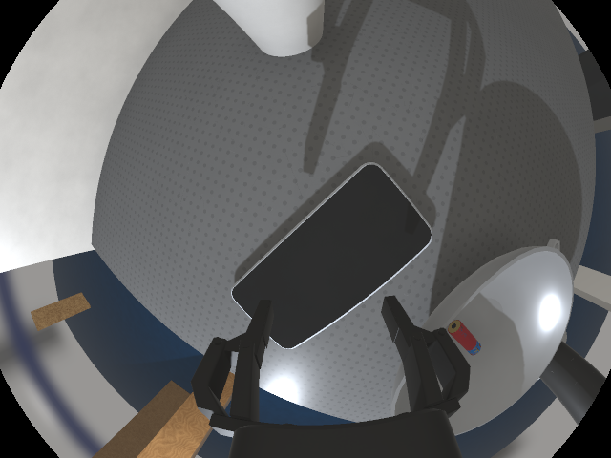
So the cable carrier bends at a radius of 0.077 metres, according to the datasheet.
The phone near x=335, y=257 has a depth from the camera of 0.15 metres.
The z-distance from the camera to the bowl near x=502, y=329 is 0.13 metres.
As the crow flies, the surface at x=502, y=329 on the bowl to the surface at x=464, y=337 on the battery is 0.07 metres.
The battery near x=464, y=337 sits 0.13 metres from the camera.
